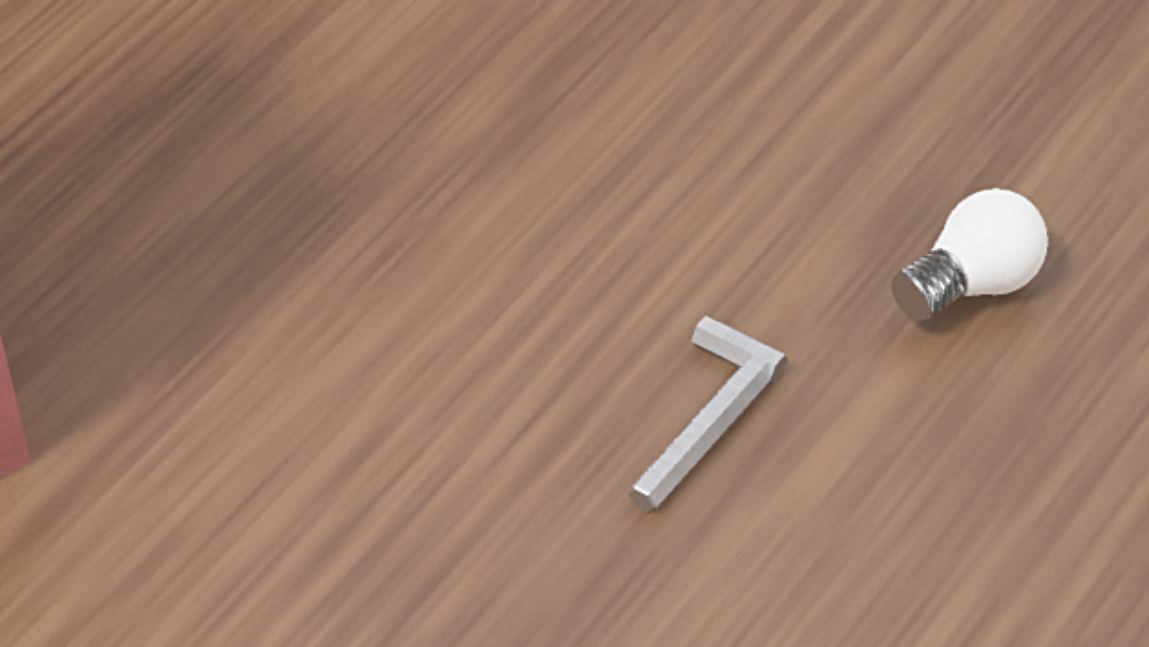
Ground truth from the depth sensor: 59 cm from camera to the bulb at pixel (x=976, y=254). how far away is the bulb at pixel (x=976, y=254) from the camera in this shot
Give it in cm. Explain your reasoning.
Depth = 59.0 cm (from the question)
Answer: 59.0 cm
